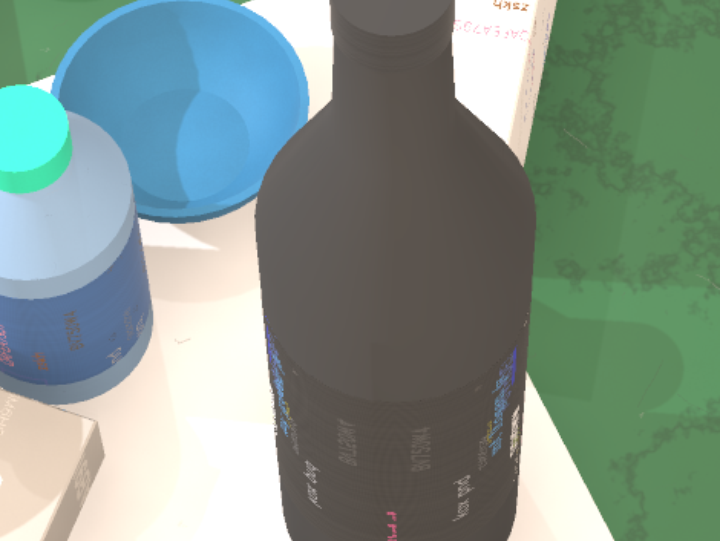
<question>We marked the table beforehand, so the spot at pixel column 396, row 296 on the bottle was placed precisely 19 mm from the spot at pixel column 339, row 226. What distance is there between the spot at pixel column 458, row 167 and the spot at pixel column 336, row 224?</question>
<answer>27 mm.</answer>
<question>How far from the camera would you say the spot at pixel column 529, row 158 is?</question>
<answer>797 mm.</answer>
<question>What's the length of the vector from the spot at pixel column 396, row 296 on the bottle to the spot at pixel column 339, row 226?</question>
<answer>19 mm.</answer>
